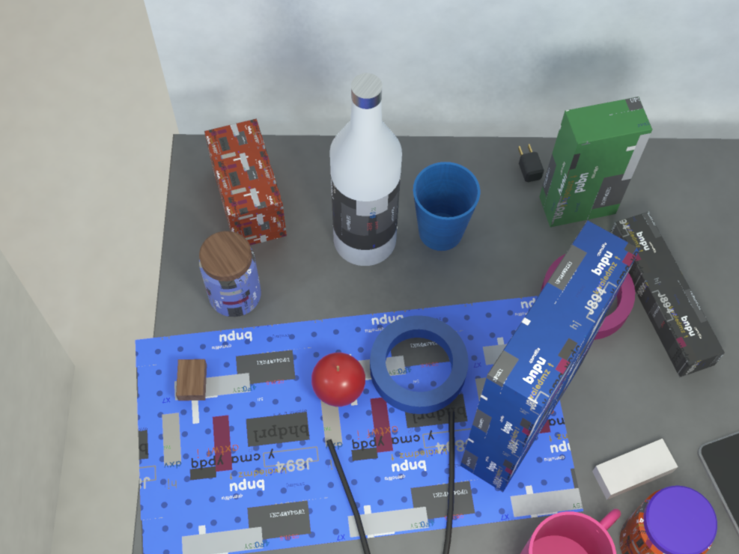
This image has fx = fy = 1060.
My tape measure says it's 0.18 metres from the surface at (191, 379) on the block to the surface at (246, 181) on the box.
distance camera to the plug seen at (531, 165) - 0.998 metres
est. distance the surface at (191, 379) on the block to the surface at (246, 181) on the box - 0.18 metres
